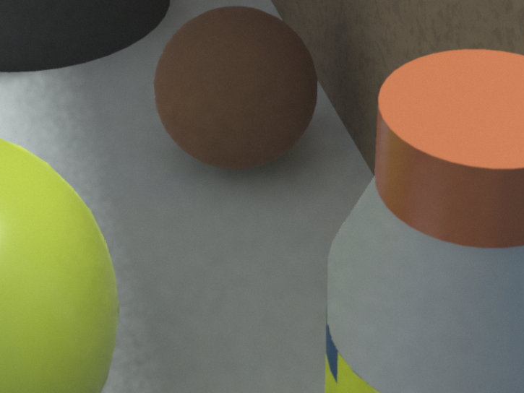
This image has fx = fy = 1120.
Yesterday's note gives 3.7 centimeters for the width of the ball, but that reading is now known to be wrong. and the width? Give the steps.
Distance ≈ 28.7 cm
Opposite edges: (154, 87), (316, 87)
Size in pixels = 316 − 154 = 162 px
Real size = distance × size in pixels ÷ focal length = 28.7 × 162 ÷ 1120 = 4.2 cm
